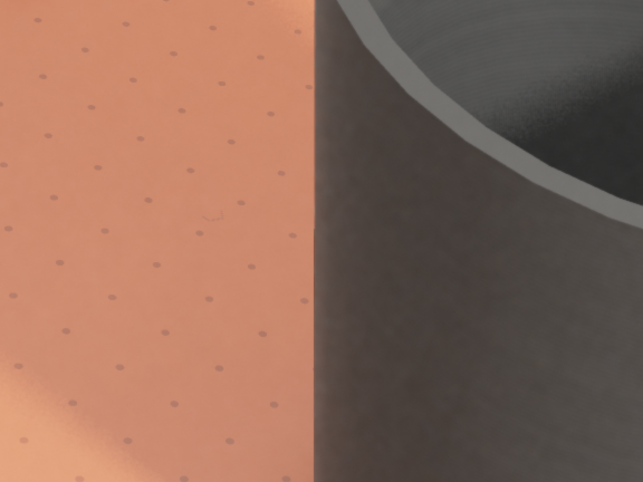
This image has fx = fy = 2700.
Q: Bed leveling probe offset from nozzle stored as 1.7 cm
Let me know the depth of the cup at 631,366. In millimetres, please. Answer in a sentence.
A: The camera is separated from the cup at 631,366 by 251 millimeters.
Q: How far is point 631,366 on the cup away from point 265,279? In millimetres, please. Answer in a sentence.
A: Point 631,366 on the cup and point 265,279 are 108 millimeters apart.
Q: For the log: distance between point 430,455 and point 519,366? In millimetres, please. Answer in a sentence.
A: The distance from point 430,455 to point 519,366 is 23 millimeters.
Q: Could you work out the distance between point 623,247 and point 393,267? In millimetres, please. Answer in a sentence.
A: The Euclidean distance from point 623,247 to point 393,267 measures 31 millimeters.
